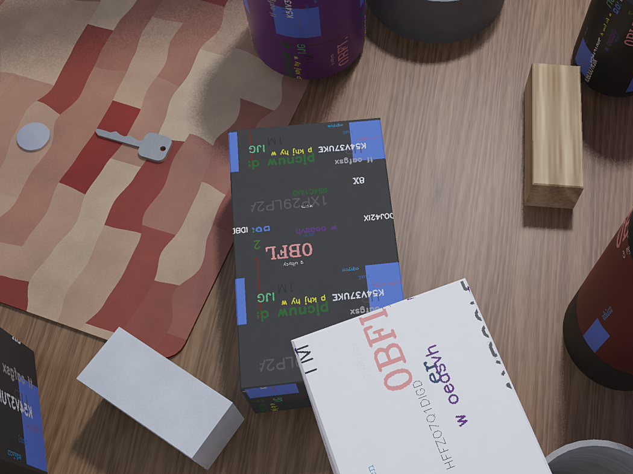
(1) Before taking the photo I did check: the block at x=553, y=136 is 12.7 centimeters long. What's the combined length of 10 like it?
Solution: That would be 127 centimeters.
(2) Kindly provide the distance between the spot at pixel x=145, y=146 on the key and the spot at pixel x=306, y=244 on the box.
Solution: I get 20.8 centimeters.
